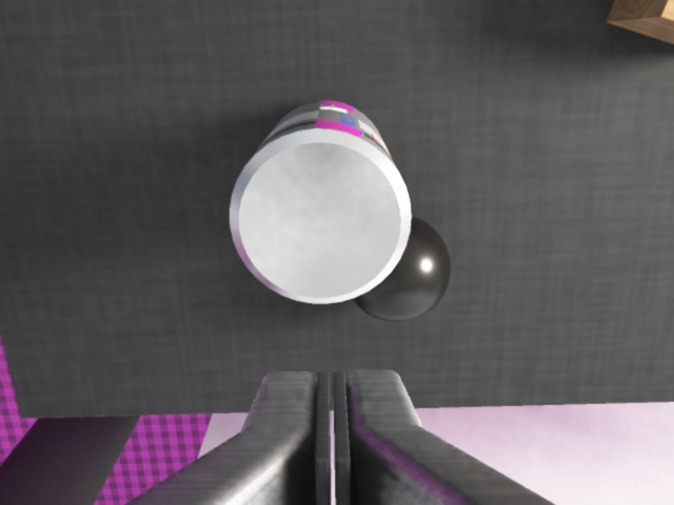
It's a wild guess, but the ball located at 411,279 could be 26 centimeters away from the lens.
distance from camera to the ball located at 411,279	28.5 centimeters.
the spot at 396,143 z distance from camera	32 centimeters.
